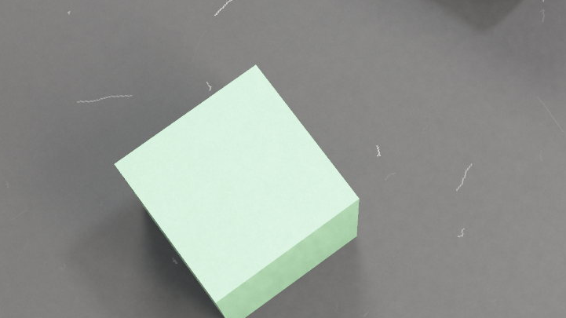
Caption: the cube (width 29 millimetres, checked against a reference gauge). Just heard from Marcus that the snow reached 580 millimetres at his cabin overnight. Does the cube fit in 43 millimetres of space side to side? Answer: yes
